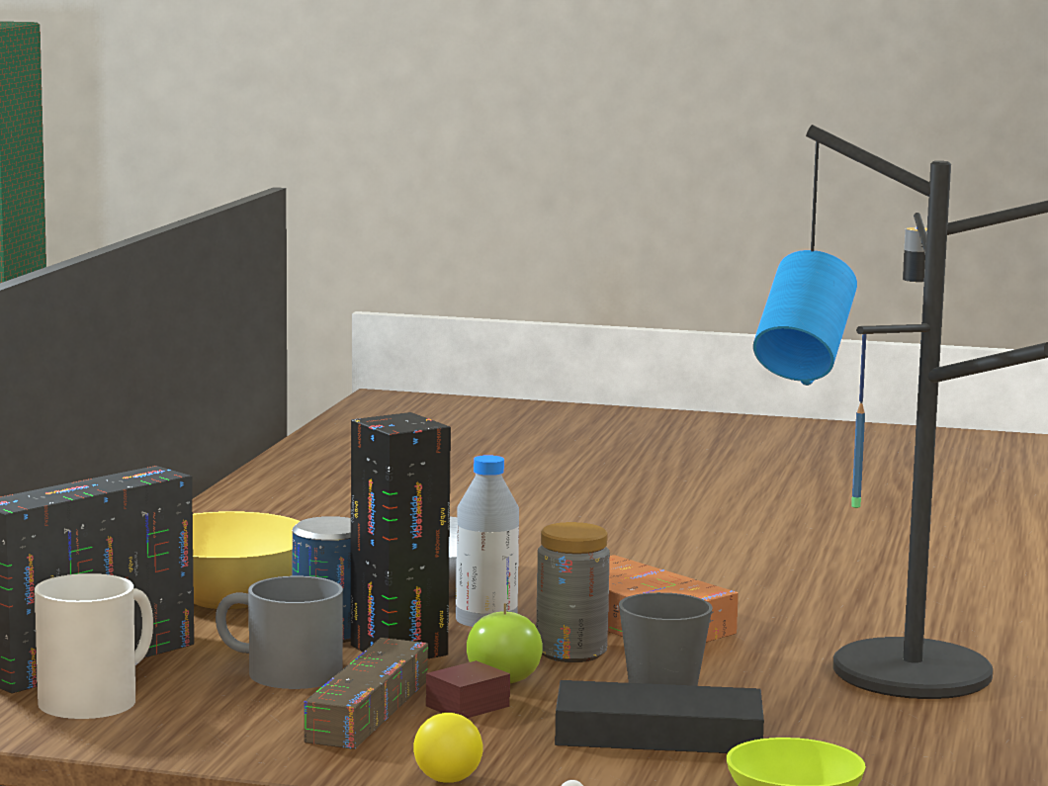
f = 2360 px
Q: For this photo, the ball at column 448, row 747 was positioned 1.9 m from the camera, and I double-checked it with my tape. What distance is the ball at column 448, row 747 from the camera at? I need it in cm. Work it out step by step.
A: Depth = 190.0 cm (given)
There's nothing to calculate: the depth is 190.0 cm.
